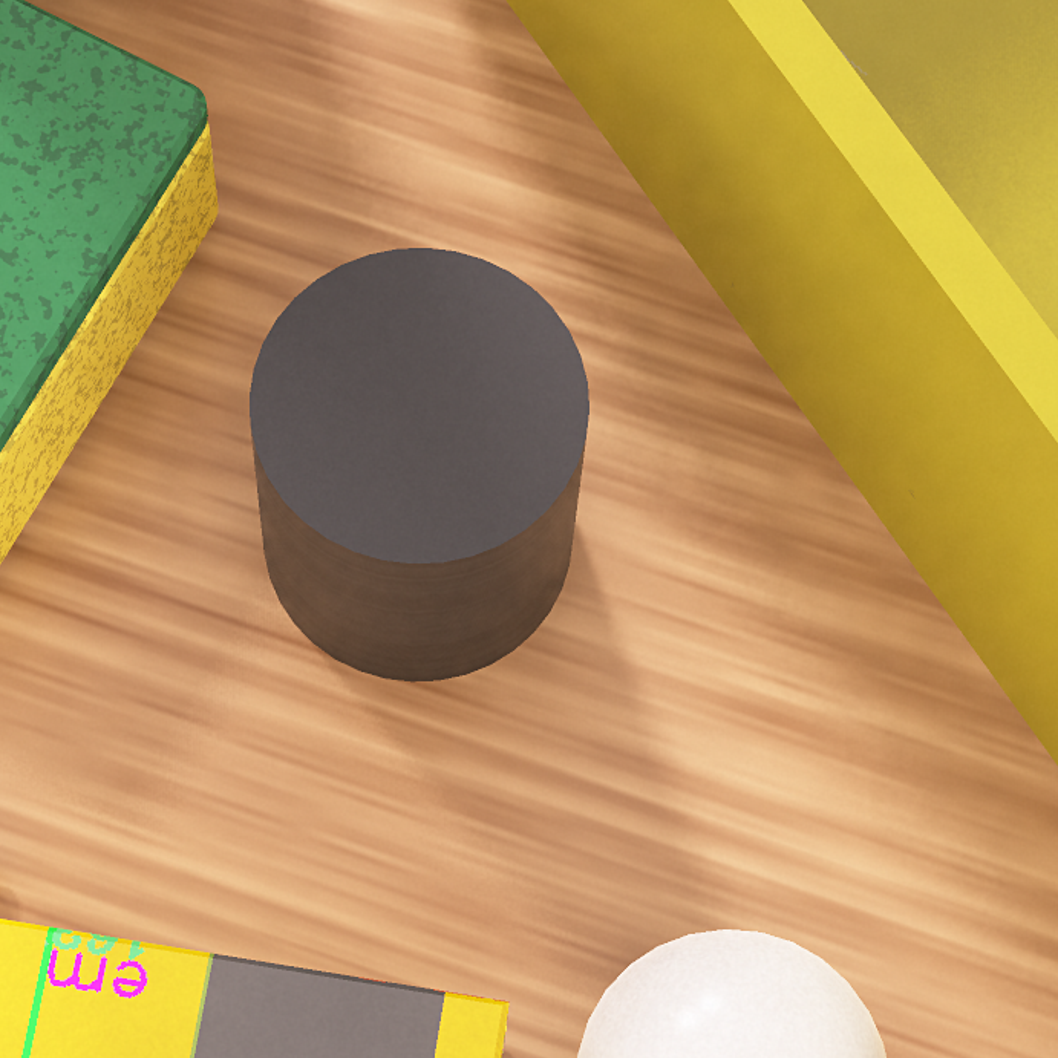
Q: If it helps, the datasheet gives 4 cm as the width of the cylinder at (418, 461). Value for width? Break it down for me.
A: True size ≈ 4.0 cm, as given
No estimate is needed, so the answer is 4.0 cm.
